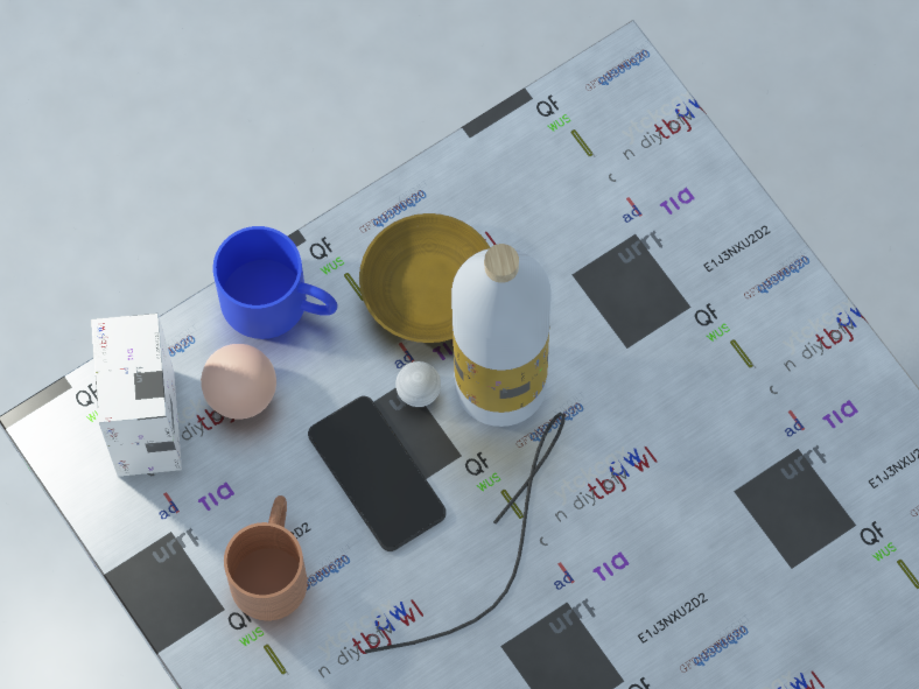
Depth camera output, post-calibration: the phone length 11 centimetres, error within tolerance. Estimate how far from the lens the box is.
221 centimetres from the camera.
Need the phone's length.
No need to estimate: it's 11 centimetres.
